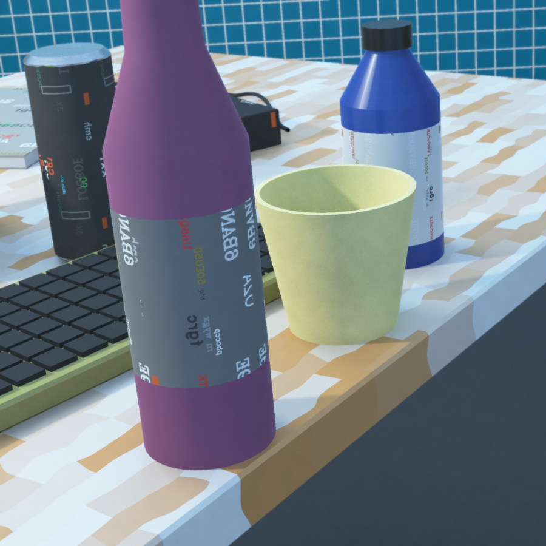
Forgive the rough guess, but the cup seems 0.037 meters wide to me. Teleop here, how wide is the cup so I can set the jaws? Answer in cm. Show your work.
Distance from the camera ≈ 59.4 cm
Edges: (270, 254), (406, 254)
Apparent size = 406 - 270 = 136 px
Focal length ≈ 1140 px
Physical size = distance from the camera * apparent size / focal length = 59.4 * 136 / 1140 = 7.1 cm
